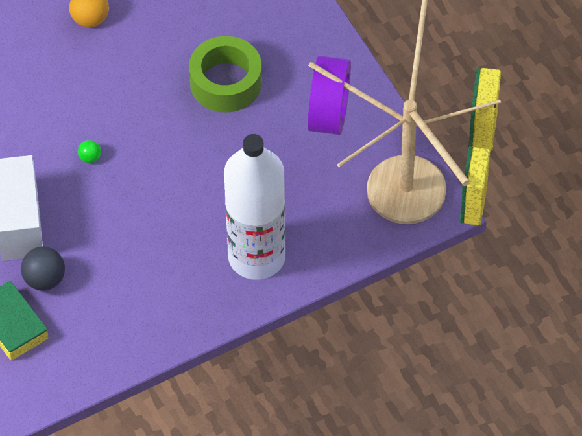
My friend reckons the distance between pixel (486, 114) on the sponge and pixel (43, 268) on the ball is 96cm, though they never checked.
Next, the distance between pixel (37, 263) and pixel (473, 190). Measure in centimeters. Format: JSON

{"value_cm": 67}

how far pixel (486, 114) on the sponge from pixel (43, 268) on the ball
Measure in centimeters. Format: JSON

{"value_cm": 70}

